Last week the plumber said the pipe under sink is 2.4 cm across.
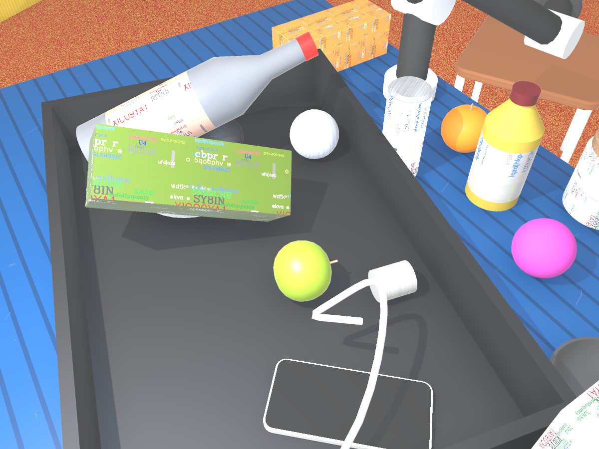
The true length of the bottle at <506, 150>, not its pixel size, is 16.4 cm.
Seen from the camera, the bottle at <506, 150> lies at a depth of 63.3 cm.
